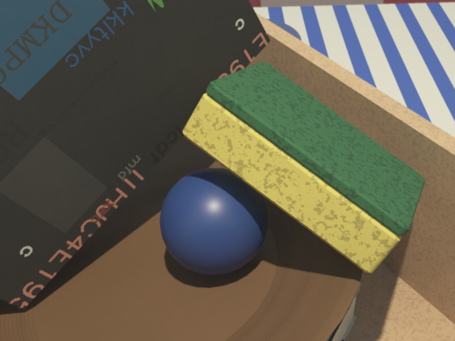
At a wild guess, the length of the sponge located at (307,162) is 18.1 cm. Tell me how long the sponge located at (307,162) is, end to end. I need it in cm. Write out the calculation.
Distance from the camera ≈ 26.7 cm
Opposite edges: (208, 85), (406, 233)
Size in the image = √((406 − 208)² + (233 − 85)²) = 247 px
Focal length ≈ 610 px
True size = distance from the camera × size in the image / focal length = 26.7 × 247 / 610 = 10.8 cm
